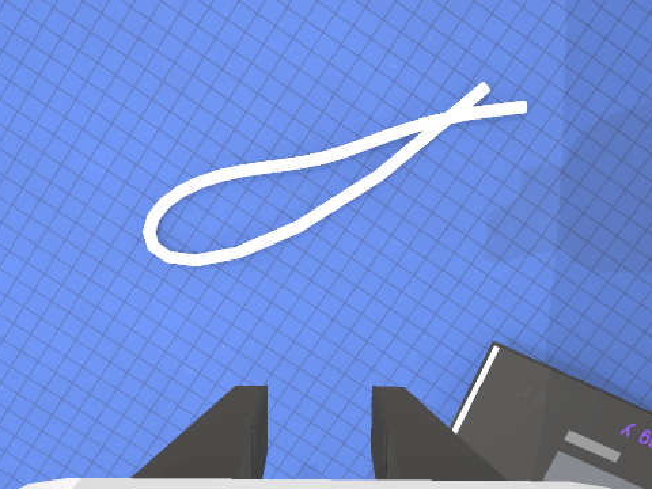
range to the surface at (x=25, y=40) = 245 millimeters
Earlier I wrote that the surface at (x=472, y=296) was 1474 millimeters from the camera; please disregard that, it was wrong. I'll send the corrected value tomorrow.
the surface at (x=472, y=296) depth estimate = 259 millimeters
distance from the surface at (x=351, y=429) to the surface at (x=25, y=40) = 255 millimeters
